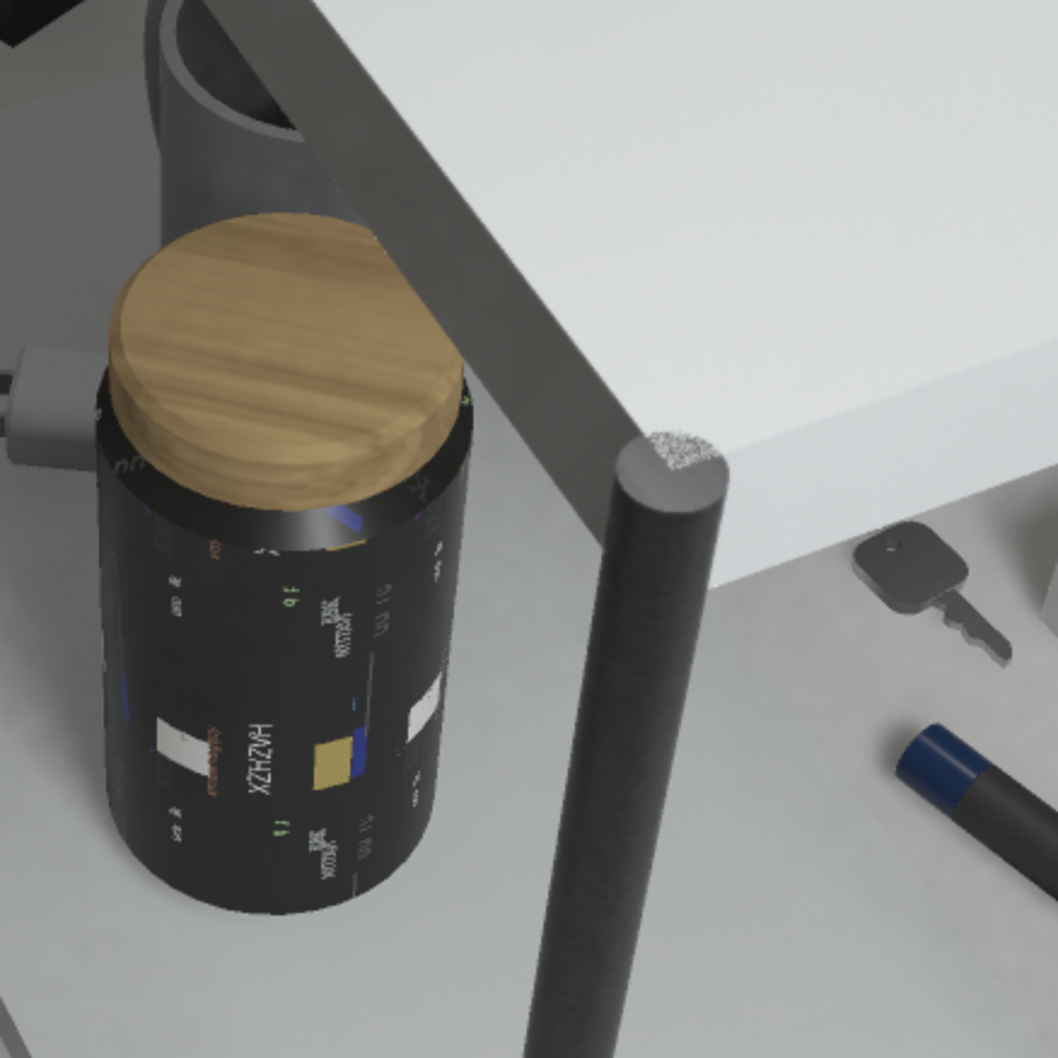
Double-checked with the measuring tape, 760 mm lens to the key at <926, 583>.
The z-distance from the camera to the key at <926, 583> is 760 mm.
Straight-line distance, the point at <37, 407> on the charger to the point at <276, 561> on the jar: 180 mm.
